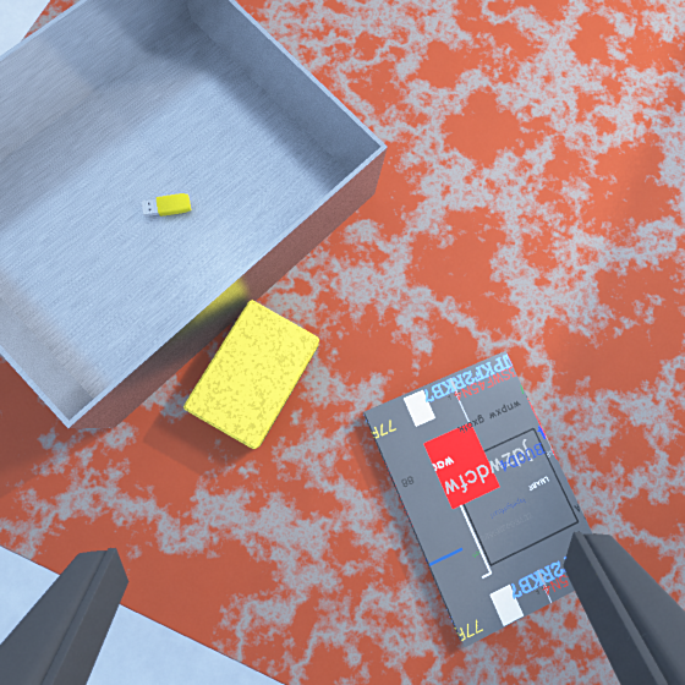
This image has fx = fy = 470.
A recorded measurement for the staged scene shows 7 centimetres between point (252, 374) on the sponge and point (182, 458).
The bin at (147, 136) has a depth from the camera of 33 centimetres.
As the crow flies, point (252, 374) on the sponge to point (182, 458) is 7 centimetres.
